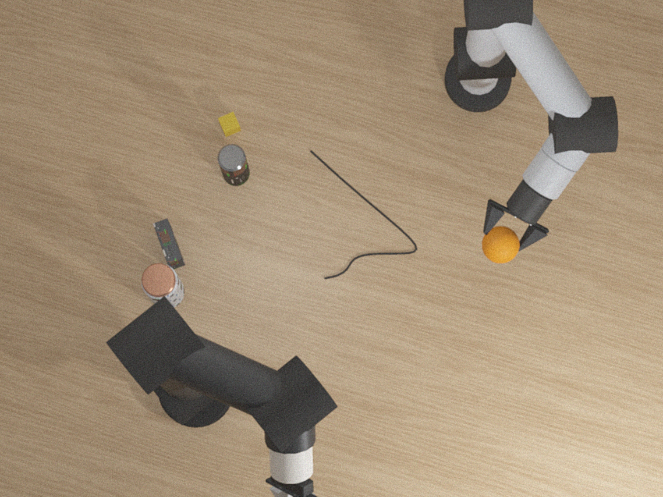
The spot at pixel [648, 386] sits 10.4 feet from the camera.
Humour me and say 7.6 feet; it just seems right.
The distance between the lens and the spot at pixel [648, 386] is 10.4 feet.
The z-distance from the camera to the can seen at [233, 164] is 10.3 feet.
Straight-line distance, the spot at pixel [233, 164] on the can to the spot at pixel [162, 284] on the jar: 0.9 feet.
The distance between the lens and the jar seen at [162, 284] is 10.1 feet.
